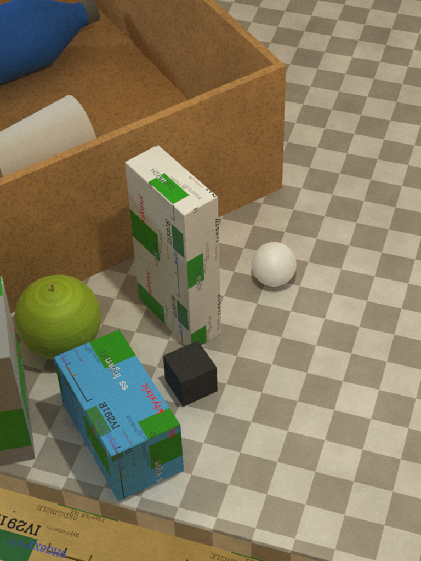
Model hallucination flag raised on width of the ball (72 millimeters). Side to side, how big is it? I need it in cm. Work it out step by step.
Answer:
Depth ~ 116.9 cm
Edge pixels: (251, 264), (296, 264)
Size in pixels = 296 - 251 = 45 px
Focal length ~ 1150 px
Physical size = depth * size in pixels / focal length = 116.9 * 45 / 1150 = 4.6 cm
